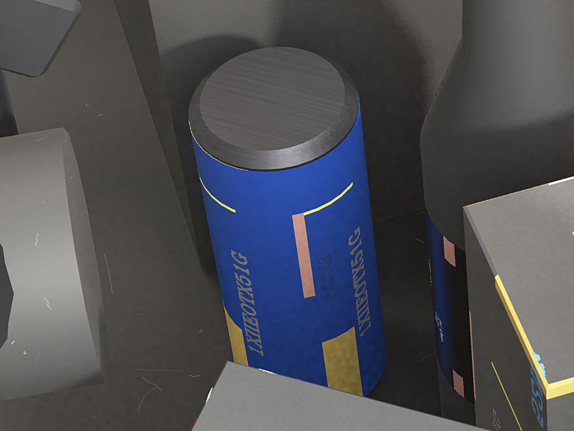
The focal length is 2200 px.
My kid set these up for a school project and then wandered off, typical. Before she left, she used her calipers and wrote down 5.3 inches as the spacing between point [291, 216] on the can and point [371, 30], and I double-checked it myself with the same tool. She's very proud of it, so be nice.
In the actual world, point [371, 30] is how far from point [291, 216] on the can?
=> 5.3 inches
